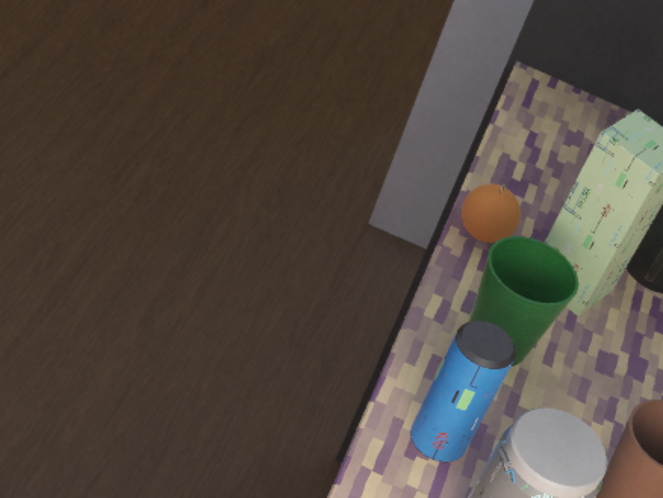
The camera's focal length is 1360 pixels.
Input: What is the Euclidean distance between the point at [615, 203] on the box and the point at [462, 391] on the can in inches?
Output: 11.4
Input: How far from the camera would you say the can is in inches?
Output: 44.7
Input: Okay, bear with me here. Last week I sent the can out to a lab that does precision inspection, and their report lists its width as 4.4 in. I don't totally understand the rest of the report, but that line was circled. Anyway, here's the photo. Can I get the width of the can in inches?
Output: 4.4
